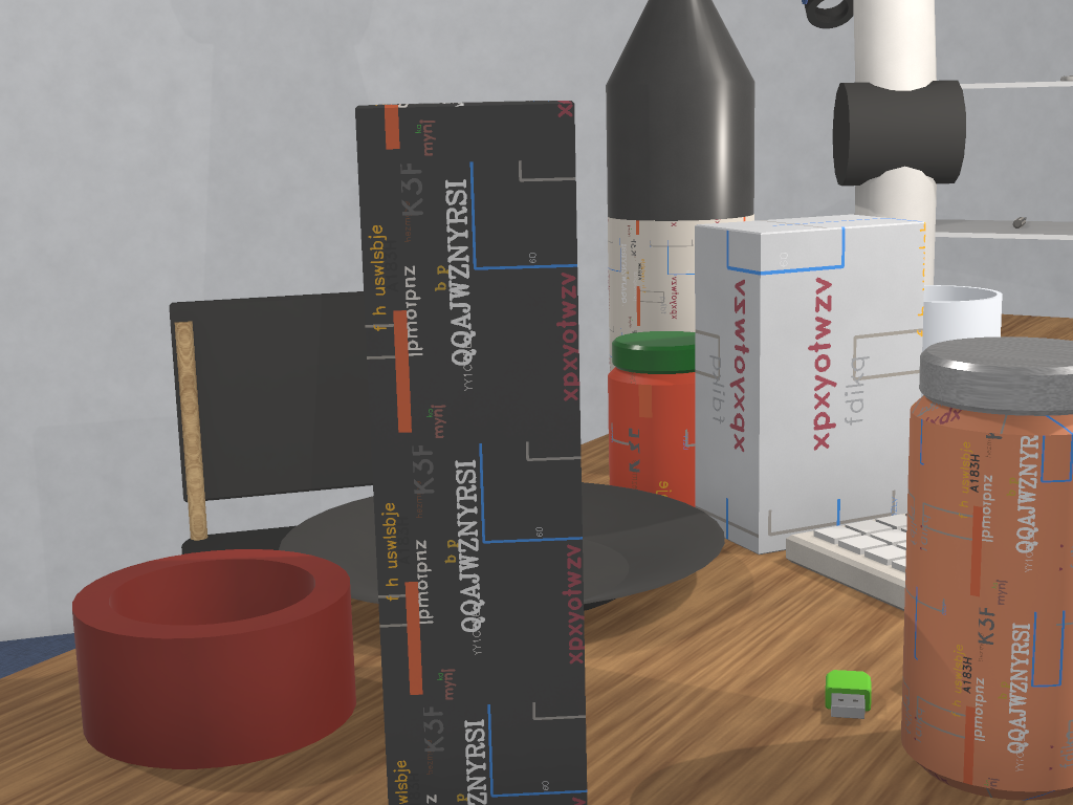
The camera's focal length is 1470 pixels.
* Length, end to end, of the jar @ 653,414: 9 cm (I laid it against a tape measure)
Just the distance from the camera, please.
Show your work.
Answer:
Actual size ~ 9.0 cm (as stated)
Edge pixels: (651, 331), (651, 492)
Size in the image = 492 - 331 = 161 px
Depth = focal length * actual size / size in the image = 1470 * 9.0 / 161 = 82.2 cm
